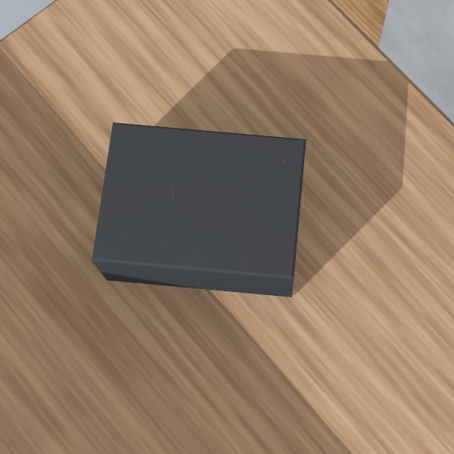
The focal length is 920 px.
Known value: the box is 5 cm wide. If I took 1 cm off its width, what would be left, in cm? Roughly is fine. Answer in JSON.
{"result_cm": 4}
